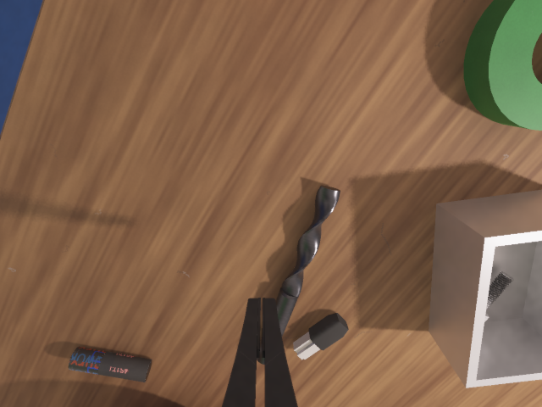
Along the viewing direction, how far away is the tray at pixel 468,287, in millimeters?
about 162 millimetres

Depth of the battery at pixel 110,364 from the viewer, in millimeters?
about 208 millimetres

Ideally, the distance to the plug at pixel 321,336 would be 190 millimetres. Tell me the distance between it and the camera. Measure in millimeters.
about 203 millimetres

